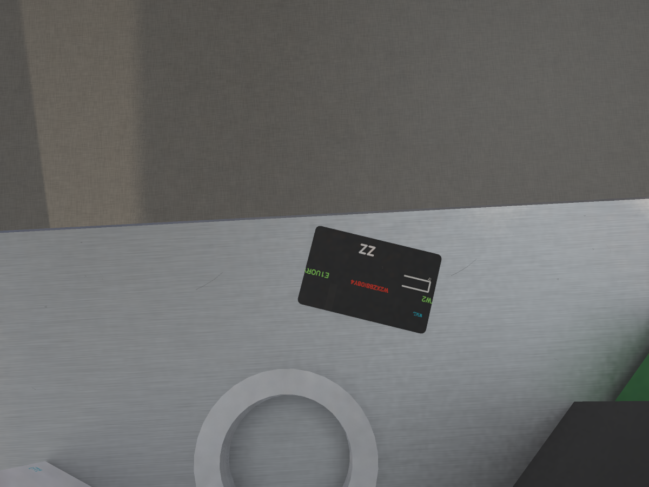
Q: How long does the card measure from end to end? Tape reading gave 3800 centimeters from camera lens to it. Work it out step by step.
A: 3800 centimeters can't be right, so I'll go by the picture.
Depth ≈ 51.9 cm
Opposite edges: (306, 264), (433, 294)
Span in the image = √((433 − 306)² + (294 − 264)²) = 130 px
Focal length ≈ 790 px
Actual span = depth × span in the image / focal length = 51.9 × 130 / 790 = 8.5 cm
